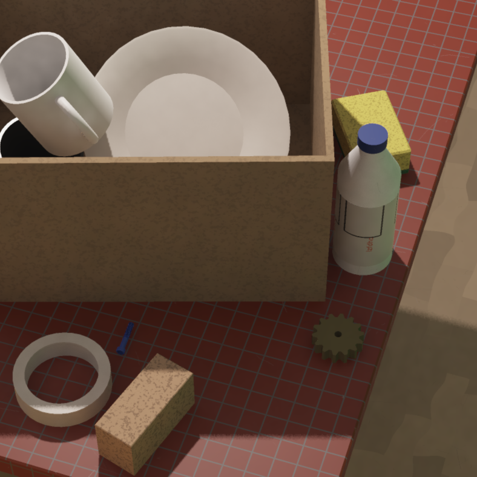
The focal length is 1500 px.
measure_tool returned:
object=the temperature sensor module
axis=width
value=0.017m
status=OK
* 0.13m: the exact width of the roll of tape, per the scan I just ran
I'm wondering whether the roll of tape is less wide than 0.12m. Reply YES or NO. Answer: NO.
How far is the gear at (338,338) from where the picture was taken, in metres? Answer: 2.04
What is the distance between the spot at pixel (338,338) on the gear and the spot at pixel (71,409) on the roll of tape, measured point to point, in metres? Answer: 0.38
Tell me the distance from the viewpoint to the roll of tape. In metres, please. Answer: 1.97
